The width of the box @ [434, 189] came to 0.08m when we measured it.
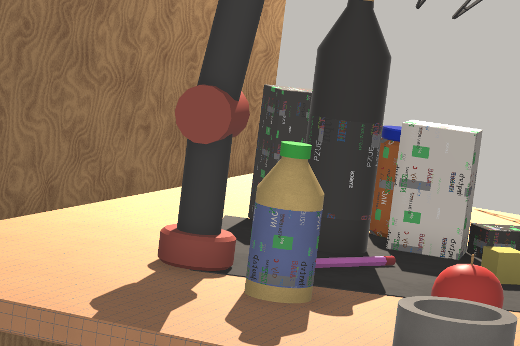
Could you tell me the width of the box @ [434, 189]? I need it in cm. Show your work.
Physical span = 8.0 cm (your figure)
Answer: 8.0 cm
